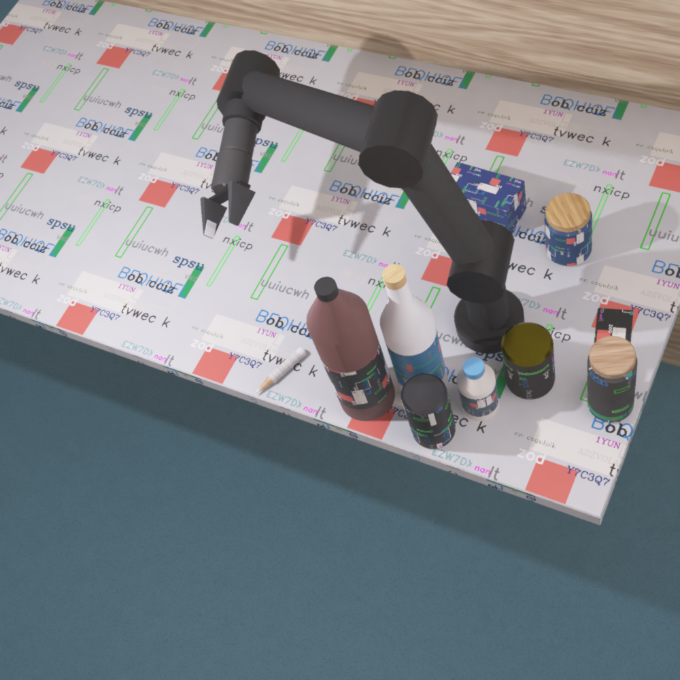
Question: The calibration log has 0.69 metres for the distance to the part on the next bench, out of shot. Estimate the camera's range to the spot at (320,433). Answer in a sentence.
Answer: In camera coordinates, the spot at (320,433) has a depth of 2.57 metres.

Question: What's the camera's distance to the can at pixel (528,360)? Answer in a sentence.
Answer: The range from the camera to the can at pixel (528,360) is 1.45 metres.

